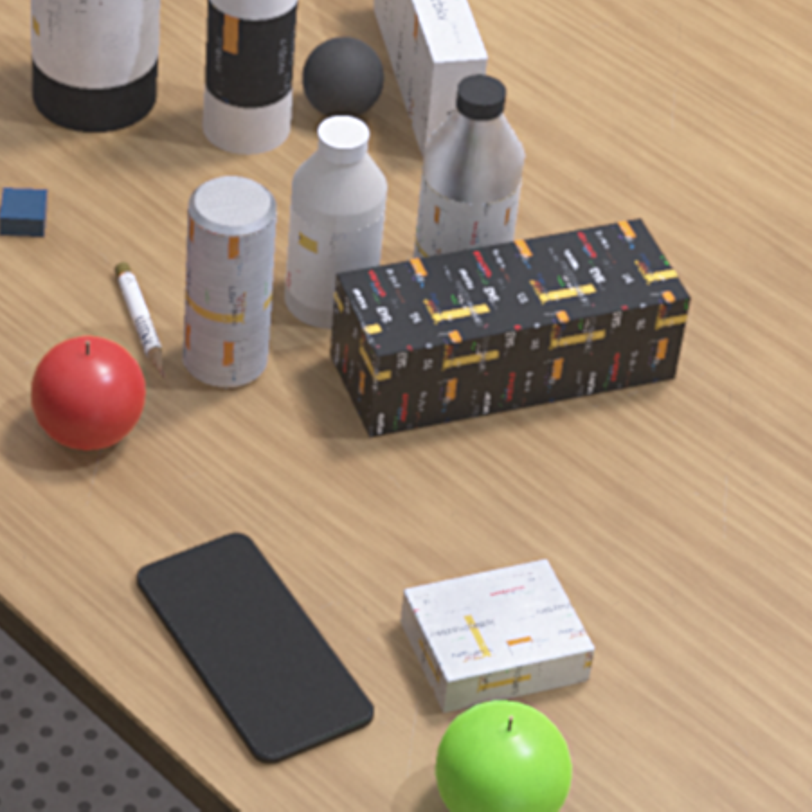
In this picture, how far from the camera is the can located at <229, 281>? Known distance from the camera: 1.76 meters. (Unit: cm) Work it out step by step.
Distance ≈ 176.0 cm, as given
No estimate is needed, so the answer is 176.0 cm.
